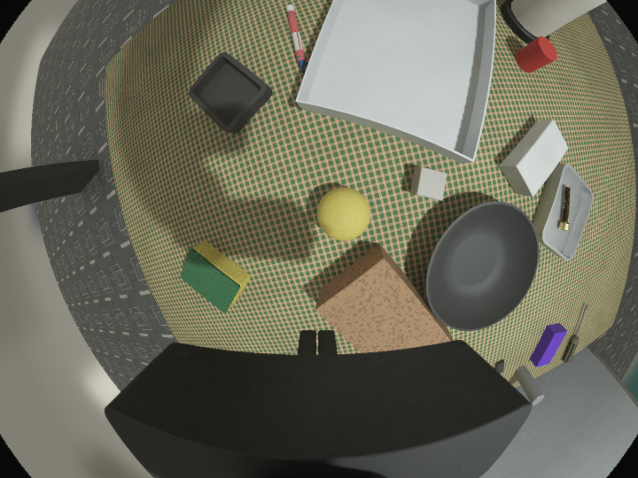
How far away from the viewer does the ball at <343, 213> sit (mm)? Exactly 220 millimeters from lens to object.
Using the given value, 220 millimeters.
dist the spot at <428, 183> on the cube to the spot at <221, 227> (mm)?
It comes to 271 millimeters.
